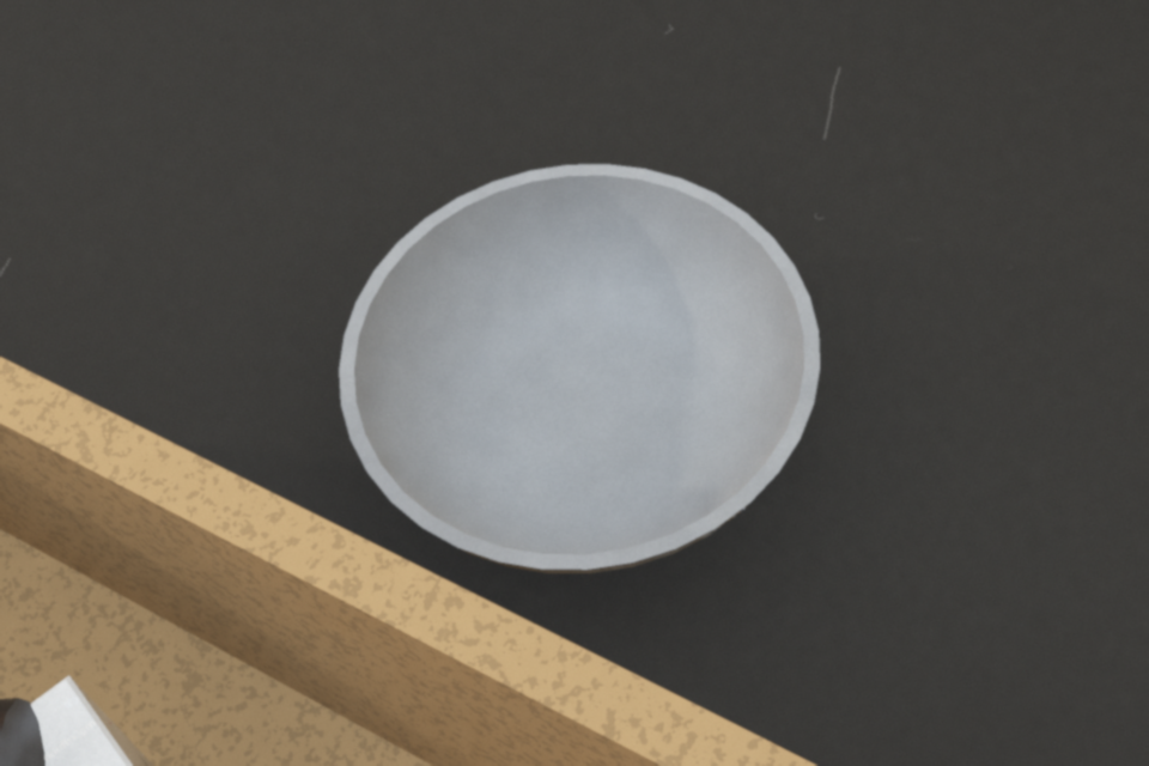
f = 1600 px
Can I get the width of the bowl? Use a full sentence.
The span of the bowl from edge to edge is 0.094 m.

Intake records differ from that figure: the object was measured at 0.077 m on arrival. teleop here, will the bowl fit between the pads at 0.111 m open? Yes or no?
yes

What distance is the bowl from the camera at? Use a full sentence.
The bowl is at a depth of 0.277 m.

